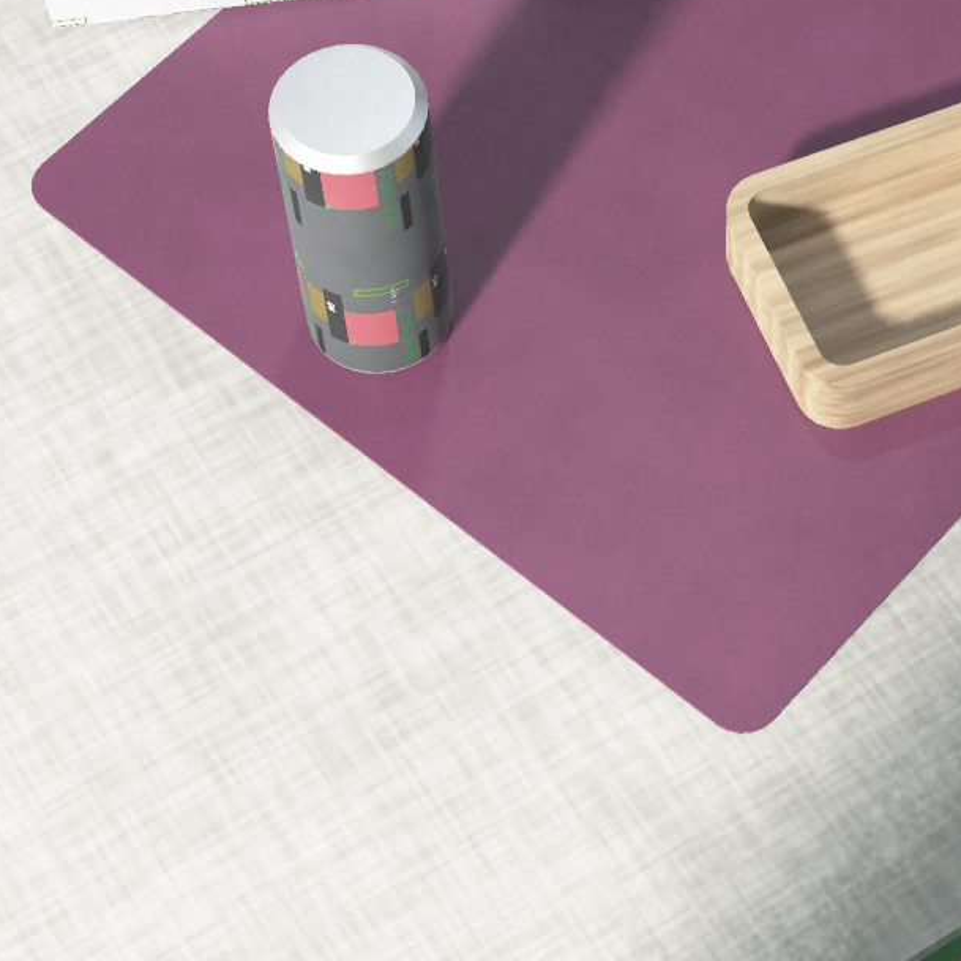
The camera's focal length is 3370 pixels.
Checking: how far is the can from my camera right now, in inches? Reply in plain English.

The can is at a depth of 44.2 in.

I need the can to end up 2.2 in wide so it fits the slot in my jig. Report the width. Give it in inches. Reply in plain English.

The can has a width of 2 in.

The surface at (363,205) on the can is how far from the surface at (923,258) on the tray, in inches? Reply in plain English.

The direct distance between the surface at (923,258) on the tray and the surface at (363,205) on the can works out to 9 in.

